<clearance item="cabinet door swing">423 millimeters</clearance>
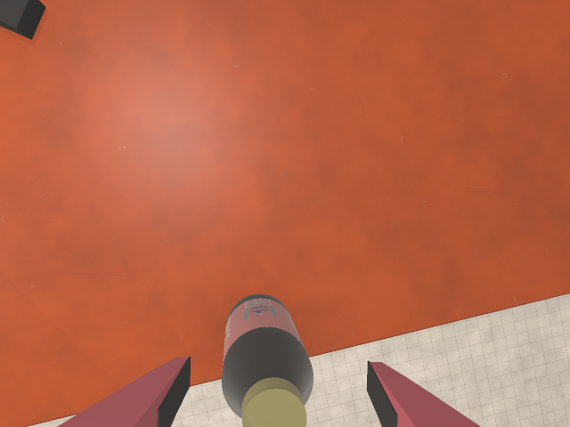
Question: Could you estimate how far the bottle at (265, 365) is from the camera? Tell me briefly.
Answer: Close to 230 millimeters.

